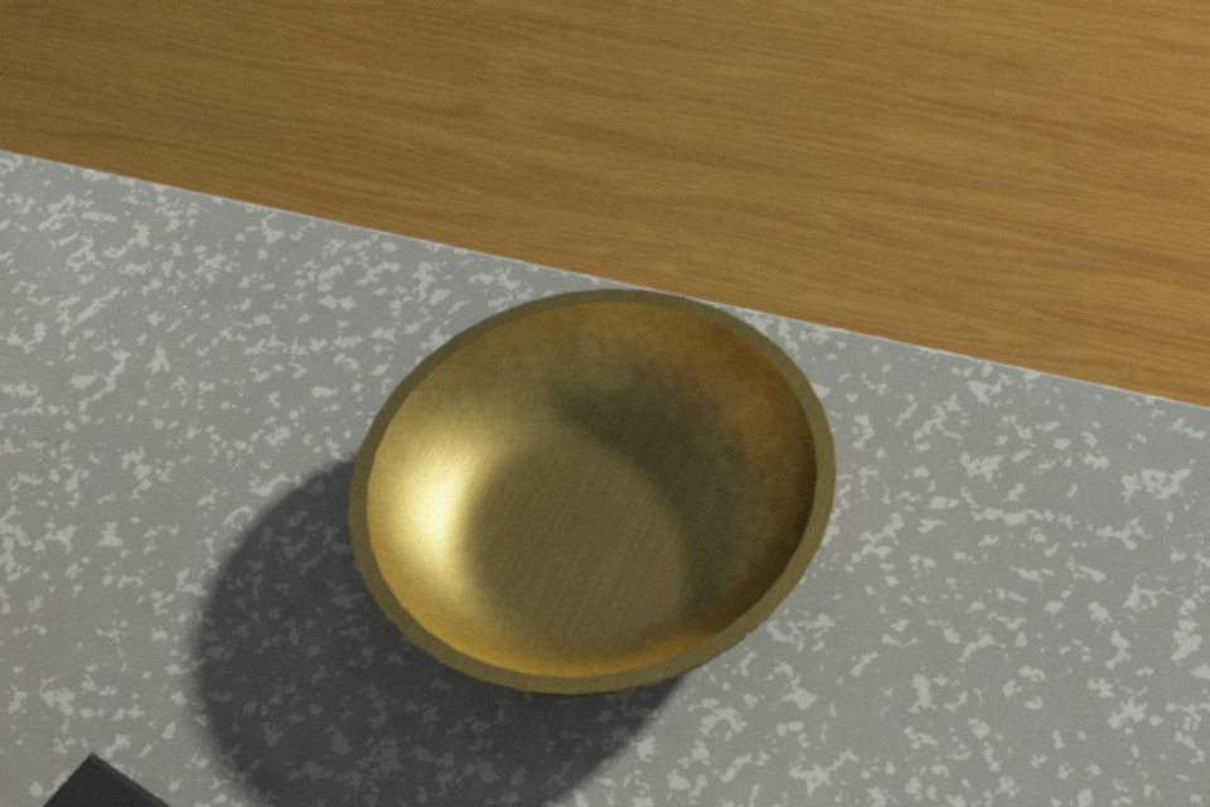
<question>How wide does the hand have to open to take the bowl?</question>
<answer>Maybe 3.1 inches.</answer>
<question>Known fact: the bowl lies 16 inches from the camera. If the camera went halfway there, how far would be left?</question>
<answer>Going by the figure you gave, it's 8 inches.</answer>
